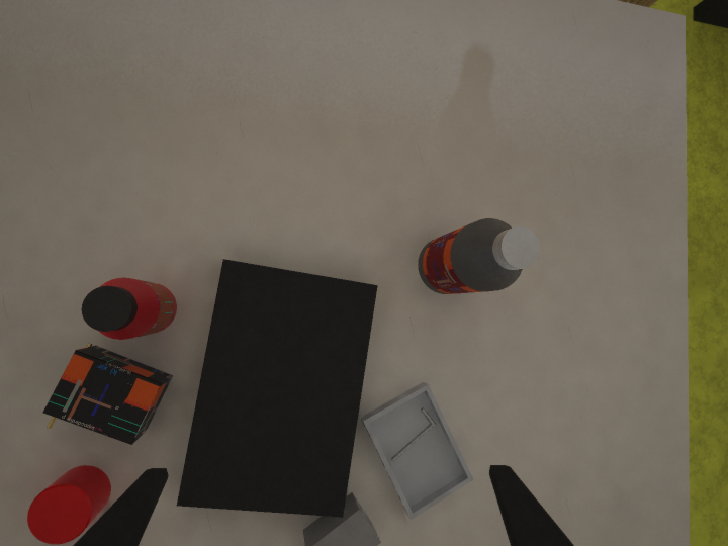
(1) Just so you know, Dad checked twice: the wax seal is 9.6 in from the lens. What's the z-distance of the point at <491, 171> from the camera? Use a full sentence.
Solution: The scene depth at the point at <491, 171> is 18.5 in.
